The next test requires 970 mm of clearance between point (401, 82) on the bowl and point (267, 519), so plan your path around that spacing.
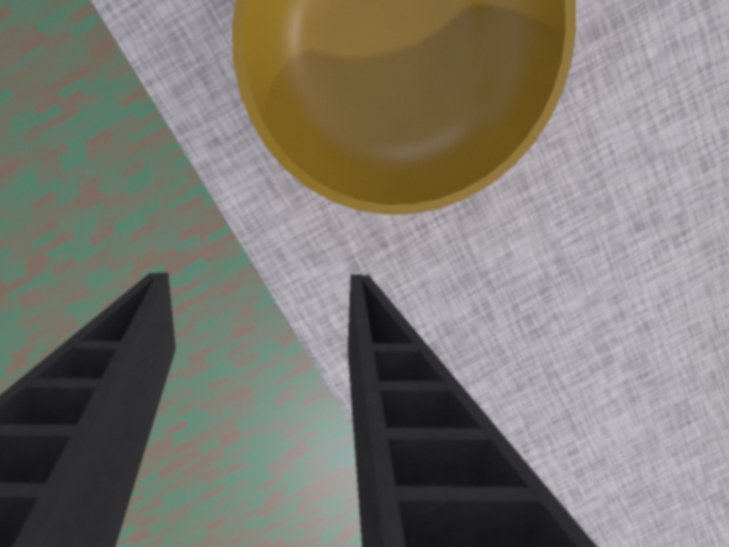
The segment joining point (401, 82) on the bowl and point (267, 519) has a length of 1031 mm.
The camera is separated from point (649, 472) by 277 mm.
